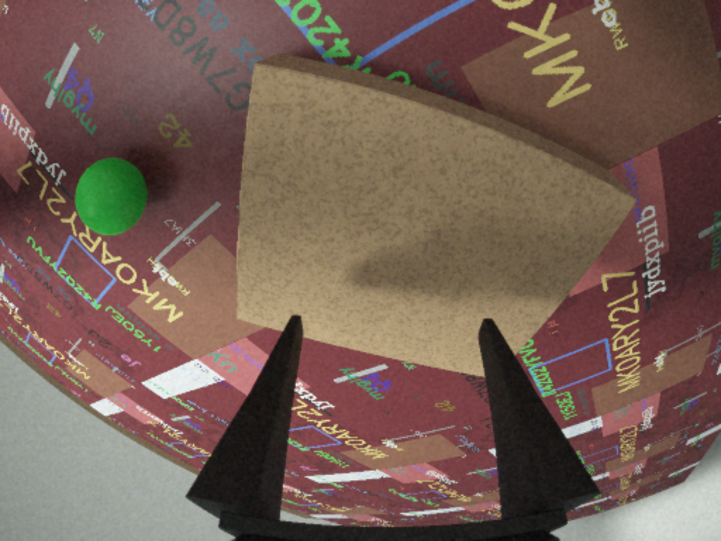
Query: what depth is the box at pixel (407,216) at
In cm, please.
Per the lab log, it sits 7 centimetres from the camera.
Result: 7 centimetres.
